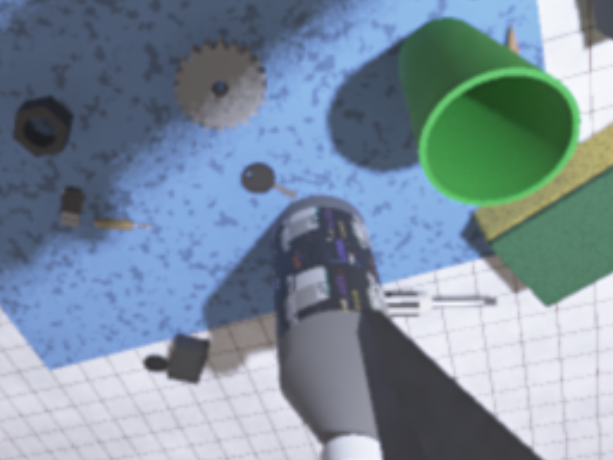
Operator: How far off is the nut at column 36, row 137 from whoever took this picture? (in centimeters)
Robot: 38.1
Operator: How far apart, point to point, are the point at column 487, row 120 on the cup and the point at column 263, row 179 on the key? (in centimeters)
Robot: 14.1
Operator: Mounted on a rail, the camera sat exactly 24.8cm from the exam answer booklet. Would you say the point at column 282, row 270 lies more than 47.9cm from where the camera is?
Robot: no
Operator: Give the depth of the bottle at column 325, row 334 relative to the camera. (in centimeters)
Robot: 32.6
